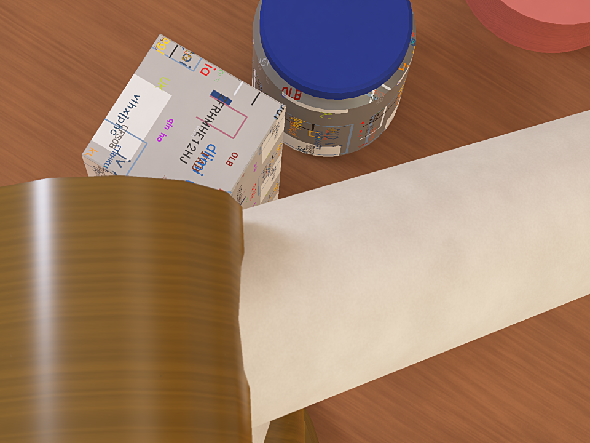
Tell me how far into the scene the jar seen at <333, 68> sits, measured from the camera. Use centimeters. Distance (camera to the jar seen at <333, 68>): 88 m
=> Roughly 88.1 cm. The 88 m figure must have the wrong number or unit.
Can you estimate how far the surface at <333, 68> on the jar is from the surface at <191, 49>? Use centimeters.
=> My estimate is 14.6 cm.
